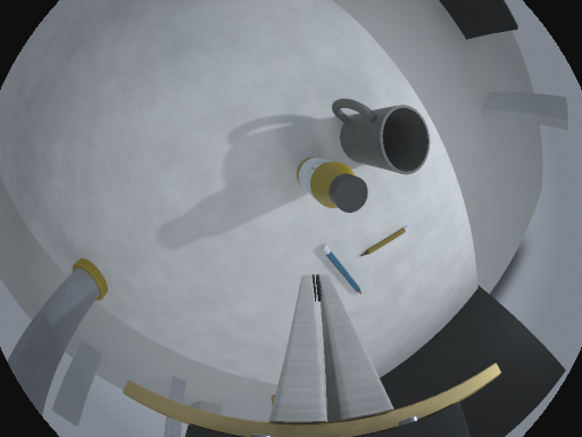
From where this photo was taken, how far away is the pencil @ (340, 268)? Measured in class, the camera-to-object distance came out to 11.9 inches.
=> From what you told me, 11.9 inches.
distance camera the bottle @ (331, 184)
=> The depth is 6.1 inches.
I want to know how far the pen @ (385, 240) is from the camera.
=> The depth is 11.9 inches.
